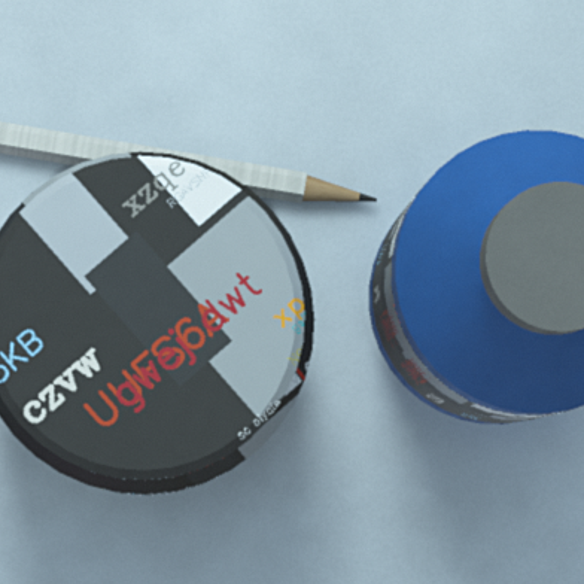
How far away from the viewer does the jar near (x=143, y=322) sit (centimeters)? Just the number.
67.1
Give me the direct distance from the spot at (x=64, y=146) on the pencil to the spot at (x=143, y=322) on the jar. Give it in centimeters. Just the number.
10.5
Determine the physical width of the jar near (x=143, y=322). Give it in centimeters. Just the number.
7.4
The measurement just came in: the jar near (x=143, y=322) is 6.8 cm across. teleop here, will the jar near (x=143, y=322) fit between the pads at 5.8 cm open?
No.
